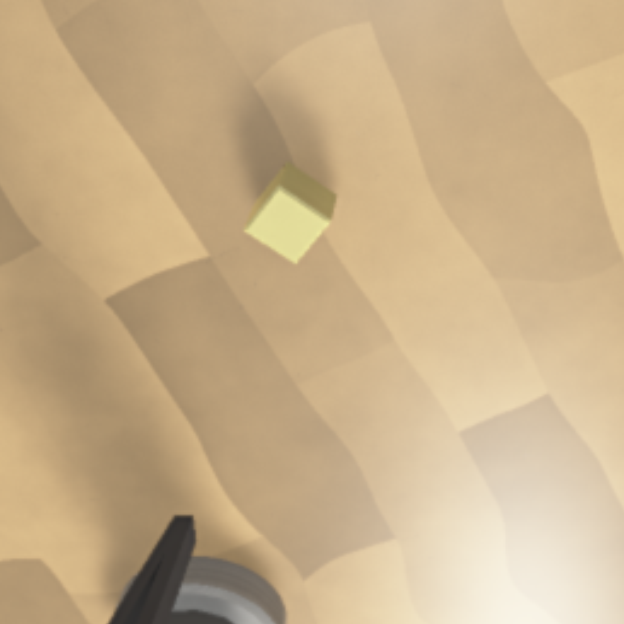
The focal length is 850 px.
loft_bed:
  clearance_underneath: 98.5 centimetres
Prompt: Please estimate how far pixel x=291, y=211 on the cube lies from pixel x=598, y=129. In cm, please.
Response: About 12.6 centimetres apart.

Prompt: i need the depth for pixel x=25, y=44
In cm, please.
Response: Maybe 33.5 centimetres.

